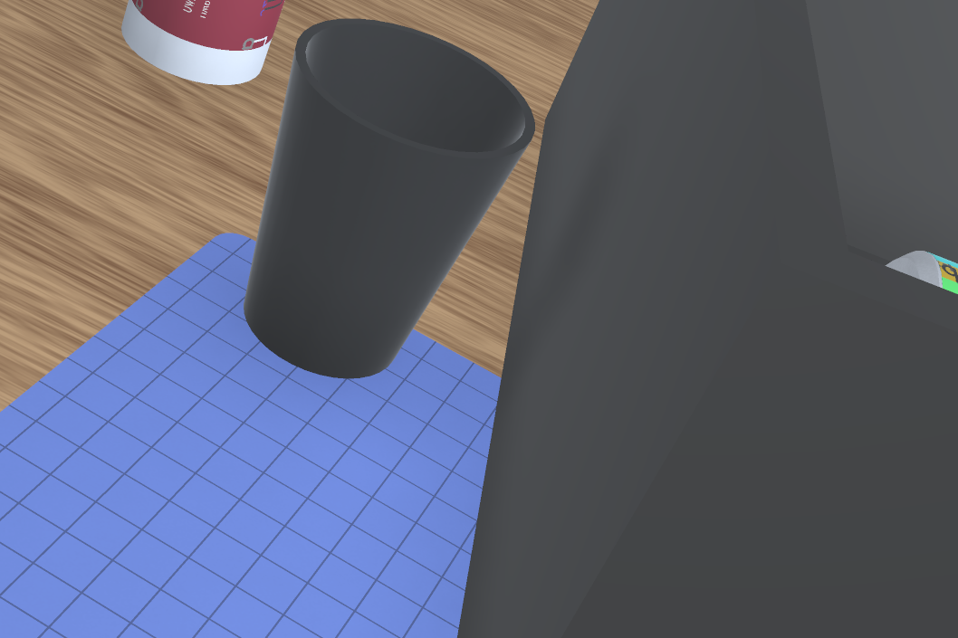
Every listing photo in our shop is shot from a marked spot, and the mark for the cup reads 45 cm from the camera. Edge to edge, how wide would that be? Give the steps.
Distance ≈ 45.0 cm (your figure)
Edges: (268, 181), (478, 224)
Size in the image = √((478 - 268)² + (224 - 181)²) = 214 px
Focal length ≈ 1610 px
Real size = distance · size in the image / focal length = 45.0 · 214 / 1610 = 6.0 cm
